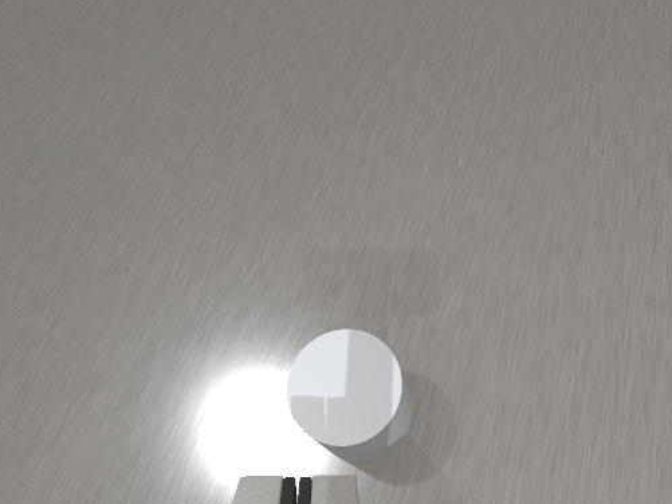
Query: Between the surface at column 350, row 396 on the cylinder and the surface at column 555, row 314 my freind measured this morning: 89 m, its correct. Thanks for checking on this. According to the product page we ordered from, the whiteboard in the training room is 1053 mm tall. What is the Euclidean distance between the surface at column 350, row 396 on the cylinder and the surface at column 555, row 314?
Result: Roughly 89 mm. The 89 m figure must have the wrong number or unit.
